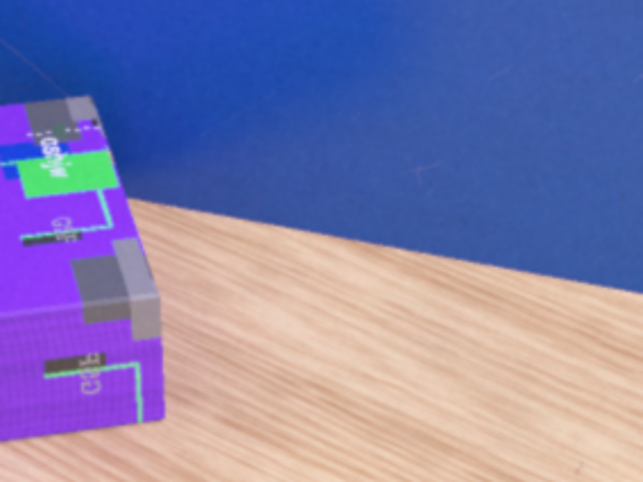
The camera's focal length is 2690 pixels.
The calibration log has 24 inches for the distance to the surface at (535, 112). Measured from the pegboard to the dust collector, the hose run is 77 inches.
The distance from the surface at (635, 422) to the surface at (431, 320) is 2 inches.
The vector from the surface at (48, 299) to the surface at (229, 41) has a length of 4 inches.
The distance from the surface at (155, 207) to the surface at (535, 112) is 4 inches.
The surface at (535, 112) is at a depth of 24 inches.
